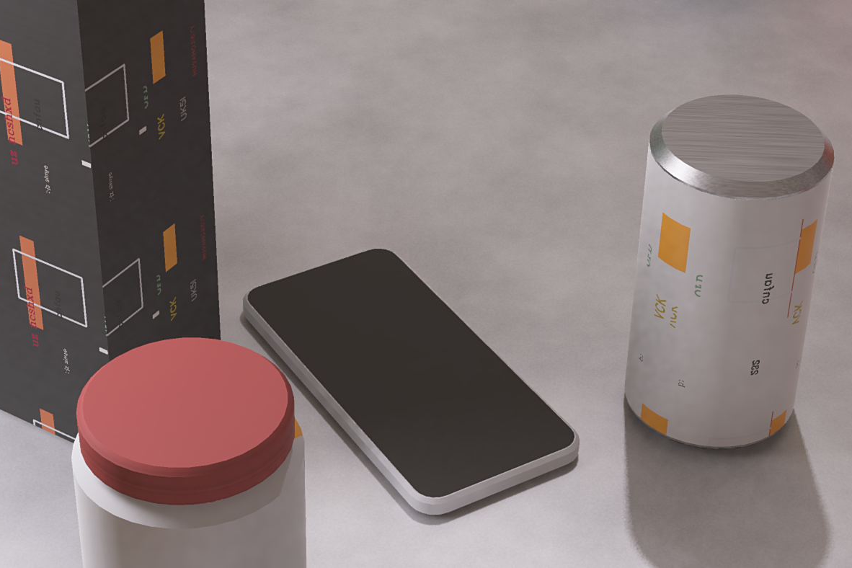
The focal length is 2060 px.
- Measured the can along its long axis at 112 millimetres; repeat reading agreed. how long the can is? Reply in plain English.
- 112 millimetres end to end.
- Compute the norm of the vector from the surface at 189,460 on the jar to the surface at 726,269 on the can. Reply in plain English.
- Straight line: 183 millimetres.
